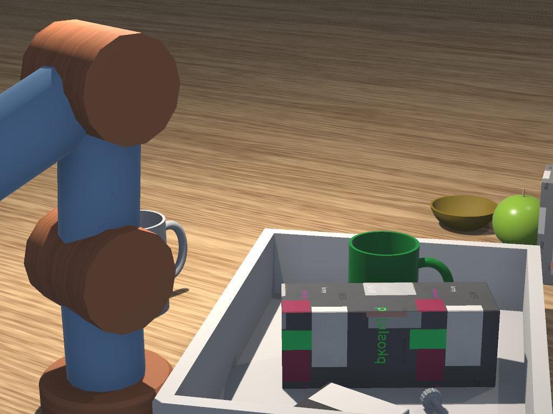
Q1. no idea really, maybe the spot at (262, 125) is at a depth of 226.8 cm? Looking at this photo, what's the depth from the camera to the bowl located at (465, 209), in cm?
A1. I'd estimate 142.6 cm.

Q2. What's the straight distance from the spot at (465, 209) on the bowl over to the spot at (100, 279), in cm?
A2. roughly 70.3 cm

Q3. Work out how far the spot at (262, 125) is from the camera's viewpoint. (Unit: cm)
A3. 192.3 cm from the camera.

